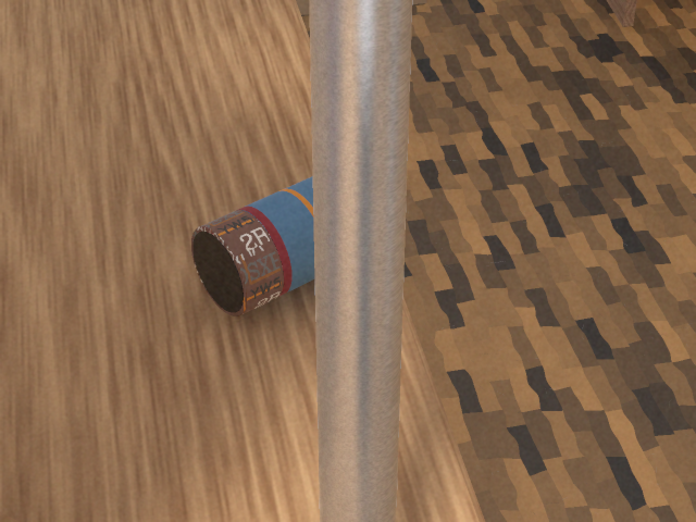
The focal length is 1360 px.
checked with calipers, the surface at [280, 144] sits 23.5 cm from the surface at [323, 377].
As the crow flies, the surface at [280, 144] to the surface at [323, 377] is 23.5 cm.
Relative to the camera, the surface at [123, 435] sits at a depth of 33 cm.
